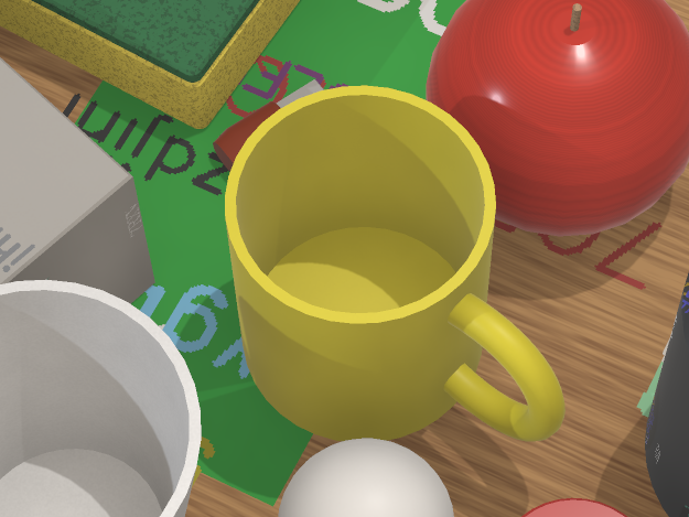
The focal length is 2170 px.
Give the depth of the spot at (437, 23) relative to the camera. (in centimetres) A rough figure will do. Approx. 70 centimeters
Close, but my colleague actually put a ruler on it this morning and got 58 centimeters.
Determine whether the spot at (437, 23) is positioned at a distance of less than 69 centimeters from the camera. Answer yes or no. Yes
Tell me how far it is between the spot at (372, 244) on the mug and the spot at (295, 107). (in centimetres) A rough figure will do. Approx. 7 centimeters
